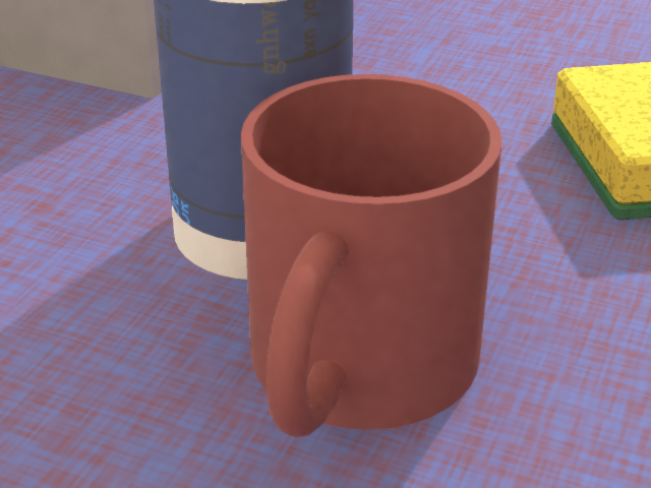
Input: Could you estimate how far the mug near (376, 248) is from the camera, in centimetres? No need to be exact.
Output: It's about 29 centimetres away.
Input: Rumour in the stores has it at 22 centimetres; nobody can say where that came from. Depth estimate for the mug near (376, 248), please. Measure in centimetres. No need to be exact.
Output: That's 29 centimetres.
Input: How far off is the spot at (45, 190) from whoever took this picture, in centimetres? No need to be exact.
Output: 43 centimetres or so.
